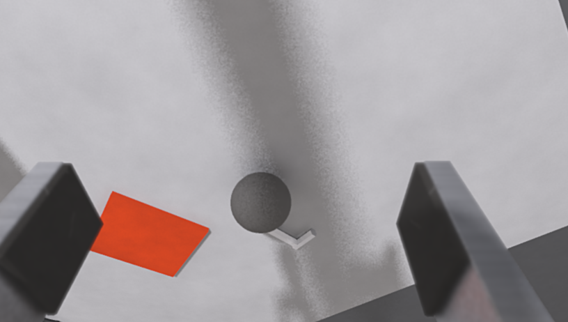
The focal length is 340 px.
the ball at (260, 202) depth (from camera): 0.22 m
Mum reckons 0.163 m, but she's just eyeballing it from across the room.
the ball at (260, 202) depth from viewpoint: 0.22 m
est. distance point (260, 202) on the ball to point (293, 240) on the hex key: 0.088 m
